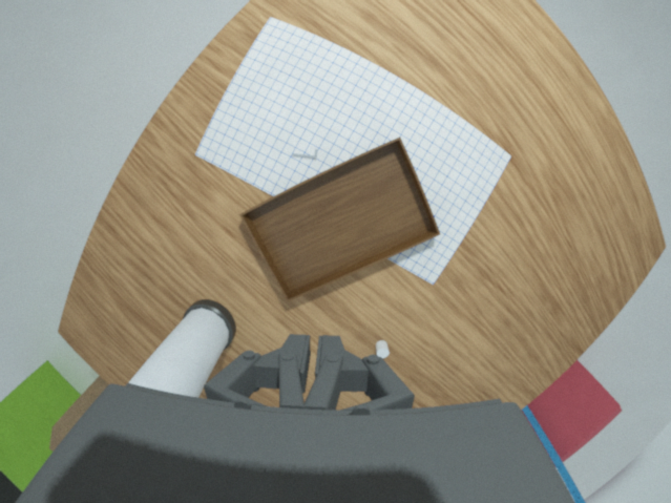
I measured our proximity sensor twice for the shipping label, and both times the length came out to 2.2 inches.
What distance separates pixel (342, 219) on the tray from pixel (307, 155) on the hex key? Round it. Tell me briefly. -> Looks like 4 inches.
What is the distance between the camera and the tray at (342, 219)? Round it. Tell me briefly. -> About 16 inches from the camera.
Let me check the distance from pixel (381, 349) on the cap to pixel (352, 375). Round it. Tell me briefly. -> Around 14 inches, point to point.
